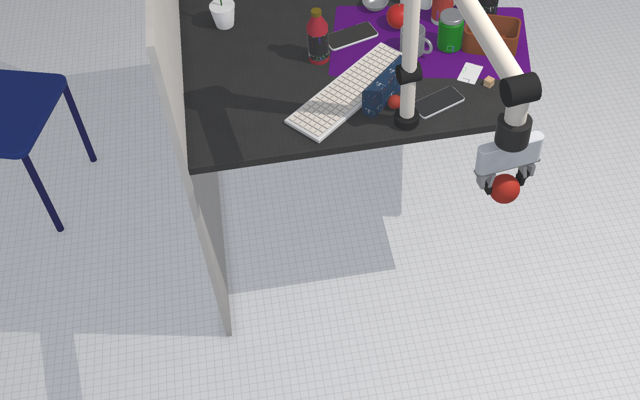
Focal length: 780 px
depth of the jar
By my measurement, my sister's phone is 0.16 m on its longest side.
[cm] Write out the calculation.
Physical size ≈ 13.1 cm
Edges: (449, 52), (452, 8)
Size in the image = √((452 − 449)² + (52 − 8)²) = 44 px
Distance = focal length × physical size ÷ size in the image = 780 × 13.1 ÷ 44 = 232.2 cm
